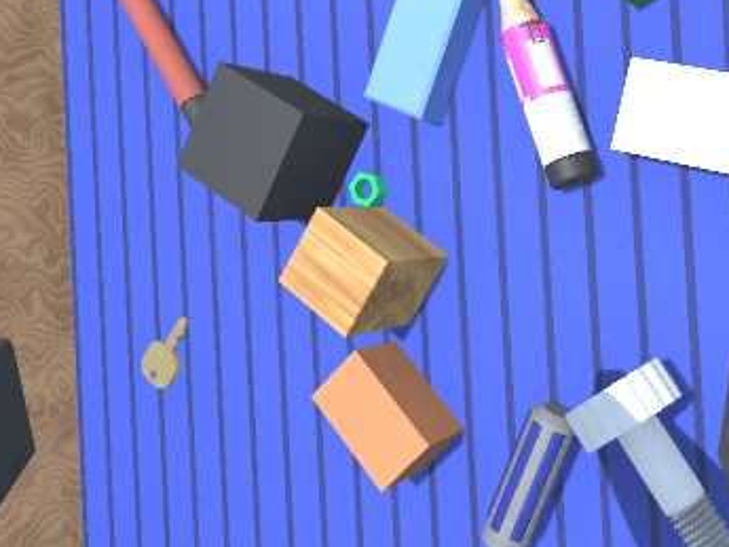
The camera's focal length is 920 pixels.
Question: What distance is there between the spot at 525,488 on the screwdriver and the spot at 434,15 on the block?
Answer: 18 centimeters.

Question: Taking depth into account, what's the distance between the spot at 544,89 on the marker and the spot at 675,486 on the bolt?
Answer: 14 centimeters.

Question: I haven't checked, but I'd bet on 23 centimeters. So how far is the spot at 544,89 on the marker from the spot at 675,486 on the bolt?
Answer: 14 centimeters.

